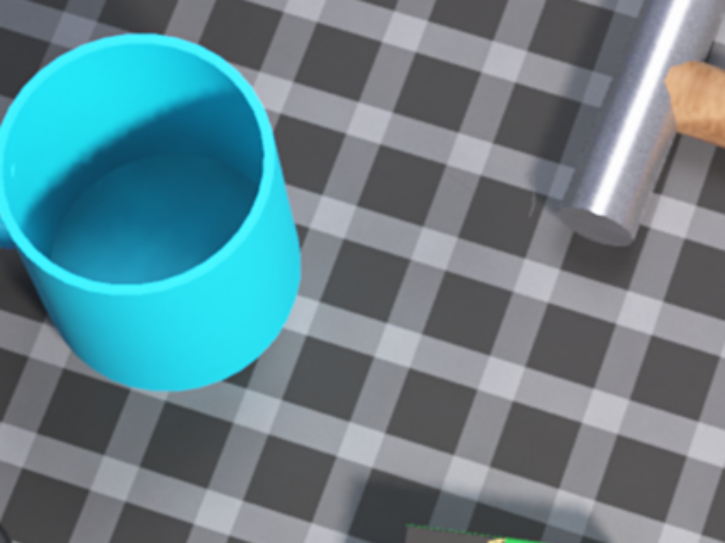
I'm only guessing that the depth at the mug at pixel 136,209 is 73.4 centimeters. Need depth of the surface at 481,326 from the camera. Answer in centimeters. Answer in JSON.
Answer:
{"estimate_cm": 100.8}
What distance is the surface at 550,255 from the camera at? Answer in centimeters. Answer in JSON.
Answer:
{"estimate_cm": 101.5}
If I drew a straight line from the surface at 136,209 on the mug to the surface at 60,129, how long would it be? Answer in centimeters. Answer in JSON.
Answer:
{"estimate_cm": 5.6}
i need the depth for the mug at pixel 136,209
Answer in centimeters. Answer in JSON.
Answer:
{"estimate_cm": 102.7}
